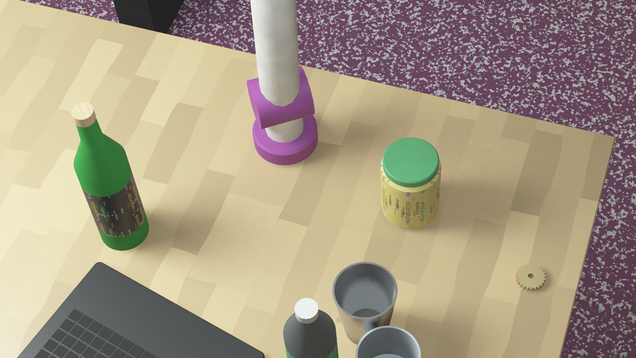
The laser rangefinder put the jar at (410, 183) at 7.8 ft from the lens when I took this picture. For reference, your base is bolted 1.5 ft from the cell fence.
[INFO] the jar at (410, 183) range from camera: 7.8 ft.
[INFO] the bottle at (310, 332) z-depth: 6.9 ft.
